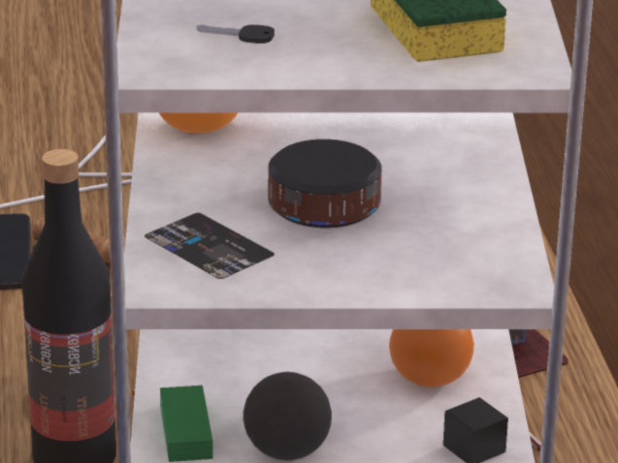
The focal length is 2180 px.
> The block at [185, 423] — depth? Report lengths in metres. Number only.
1.65
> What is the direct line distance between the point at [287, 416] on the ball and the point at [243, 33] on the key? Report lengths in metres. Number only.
0.29
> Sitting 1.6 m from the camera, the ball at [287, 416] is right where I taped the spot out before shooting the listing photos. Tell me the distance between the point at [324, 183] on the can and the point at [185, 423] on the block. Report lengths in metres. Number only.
0.22
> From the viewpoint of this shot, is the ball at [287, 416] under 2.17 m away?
Yep.
